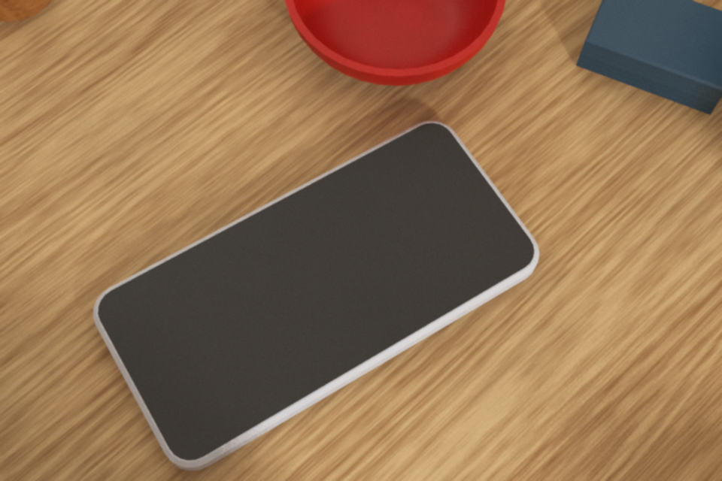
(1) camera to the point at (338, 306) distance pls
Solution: Approximately 35 cm
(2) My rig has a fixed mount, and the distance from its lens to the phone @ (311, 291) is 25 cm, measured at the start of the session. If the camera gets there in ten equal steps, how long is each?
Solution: 2.5 cm
